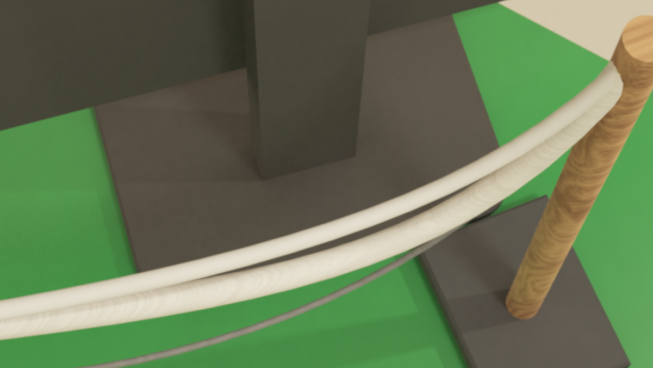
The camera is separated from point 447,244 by 86cm.
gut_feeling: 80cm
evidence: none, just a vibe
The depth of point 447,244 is 86cm.
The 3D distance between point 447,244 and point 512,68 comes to 12cm.
